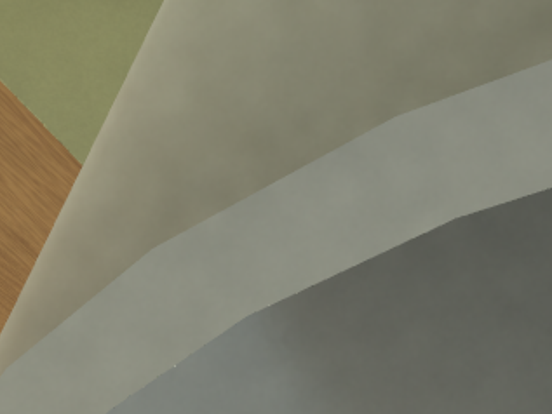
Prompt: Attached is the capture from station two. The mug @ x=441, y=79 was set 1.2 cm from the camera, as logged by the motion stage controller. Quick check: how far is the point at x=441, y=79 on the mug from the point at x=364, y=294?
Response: 7.5 cm.

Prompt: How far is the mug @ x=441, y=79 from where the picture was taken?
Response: 1.2 cm.

